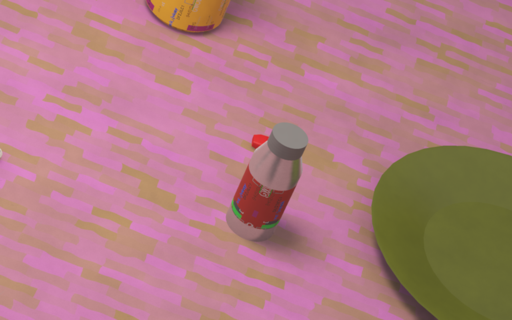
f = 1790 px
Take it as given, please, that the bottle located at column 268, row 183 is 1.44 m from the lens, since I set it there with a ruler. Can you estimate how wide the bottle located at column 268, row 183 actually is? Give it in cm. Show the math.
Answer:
Distance ≈ 144.0 cm (given)
Edges: (245, 170), (292, 192)
Span in the image = √((292 - 245)² + (192 - 170)²) = 52 px
Physical span = distance × span in the image / focal length = 144.0 × 52 / 1790 = 4.2 cm
